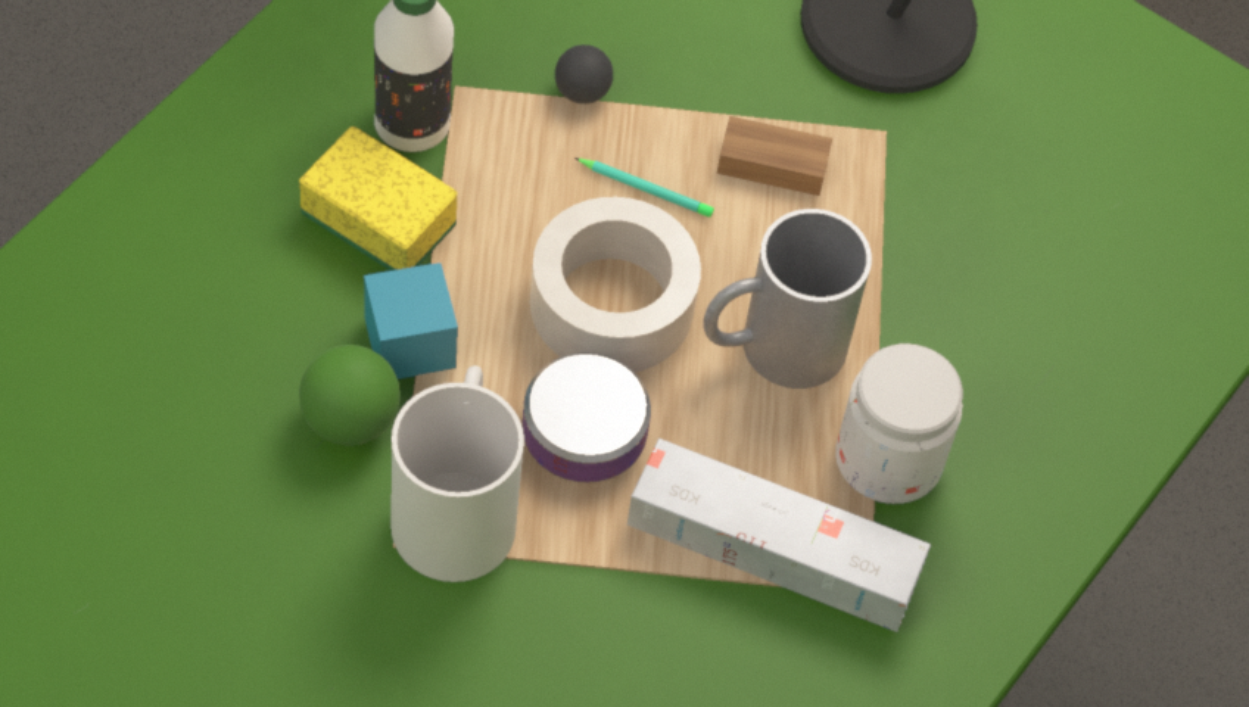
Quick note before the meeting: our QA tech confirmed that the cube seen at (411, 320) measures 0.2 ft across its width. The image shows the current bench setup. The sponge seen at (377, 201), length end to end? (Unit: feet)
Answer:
It's 0.3 ft long.
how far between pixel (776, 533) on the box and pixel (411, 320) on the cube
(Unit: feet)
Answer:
Straight line: 0.9 ft.
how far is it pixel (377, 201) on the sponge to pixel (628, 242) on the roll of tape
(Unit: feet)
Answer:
Straight line: 0.6 ft.
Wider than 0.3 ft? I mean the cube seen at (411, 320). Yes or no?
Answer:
no
